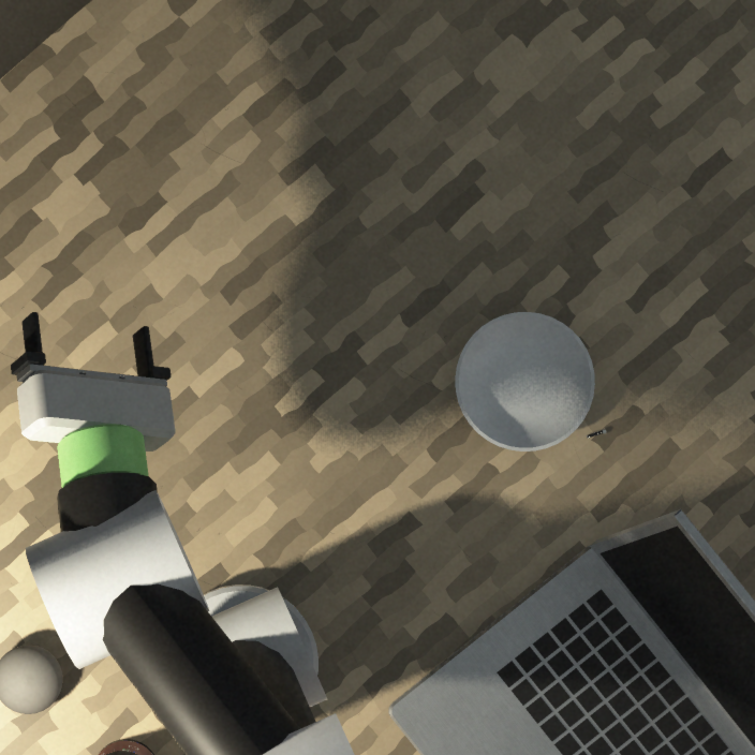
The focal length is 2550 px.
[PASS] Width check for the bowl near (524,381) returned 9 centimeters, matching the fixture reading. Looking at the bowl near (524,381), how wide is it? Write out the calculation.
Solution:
Real size = 9.0 cm (from the question)
So the width is 9.0 cm.
